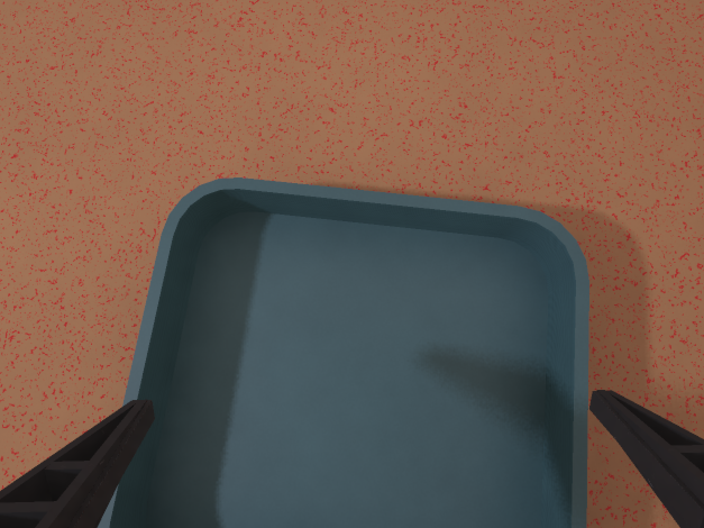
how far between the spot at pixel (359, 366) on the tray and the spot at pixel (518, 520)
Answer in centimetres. 7.5
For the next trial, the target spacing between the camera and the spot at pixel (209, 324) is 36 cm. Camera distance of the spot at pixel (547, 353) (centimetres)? 17.1
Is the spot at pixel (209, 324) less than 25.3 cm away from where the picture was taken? yep
